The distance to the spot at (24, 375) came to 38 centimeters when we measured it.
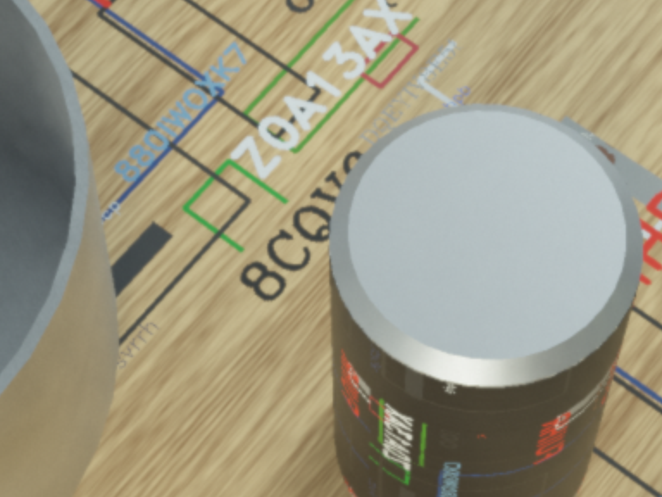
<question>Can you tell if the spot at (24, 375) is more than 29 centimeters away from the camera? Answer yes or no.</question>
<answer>yes</answer>
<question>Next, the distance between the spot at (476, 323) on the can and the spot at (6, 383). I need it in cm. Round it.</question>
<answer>~8 centimeters</answer>
